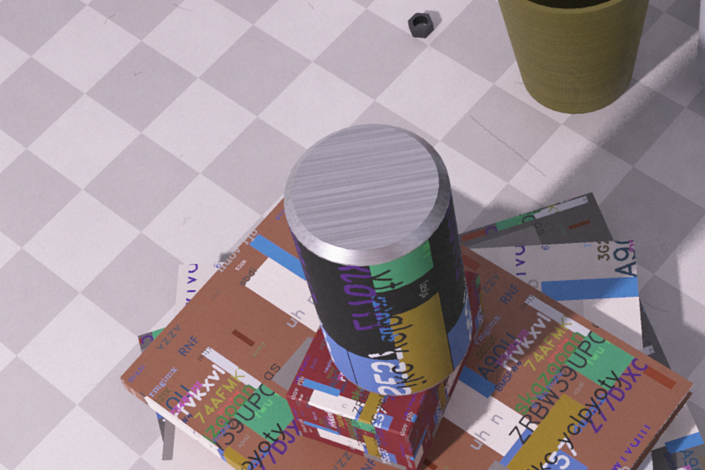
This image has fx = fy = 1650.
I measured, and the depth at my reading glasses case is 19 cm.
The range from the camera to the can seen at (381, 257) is 63 cm.
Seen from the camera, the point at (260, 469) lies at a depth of 77 cm.
